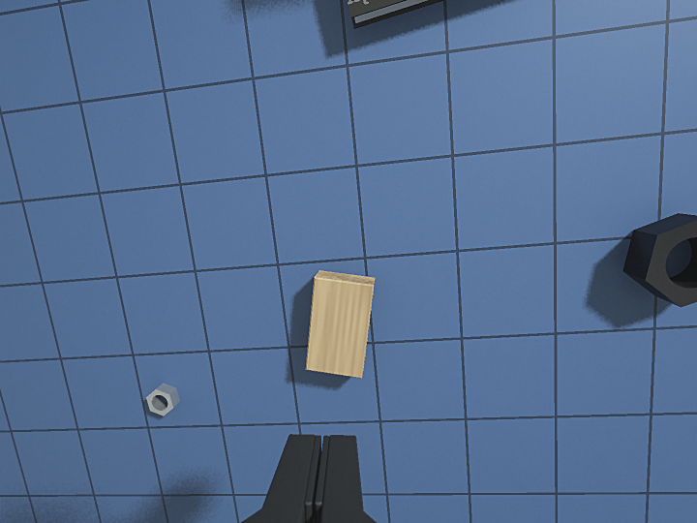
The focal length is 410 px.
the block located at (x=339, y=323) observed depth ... 22.3 centimetres
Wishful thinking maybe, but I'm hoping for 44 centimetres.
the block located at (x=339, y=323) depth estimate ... 22.3 centimetres
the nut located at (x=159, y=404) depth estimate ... 26.2 centimetres
